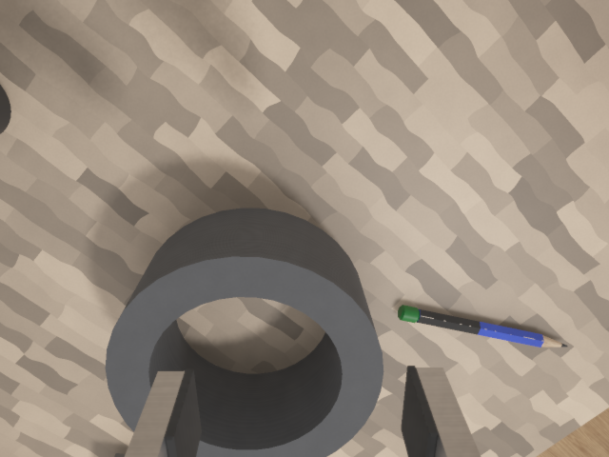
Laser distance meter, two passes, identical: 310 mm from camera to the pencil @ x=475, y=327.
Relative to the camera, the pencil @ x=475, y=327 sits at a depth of 310 mm.
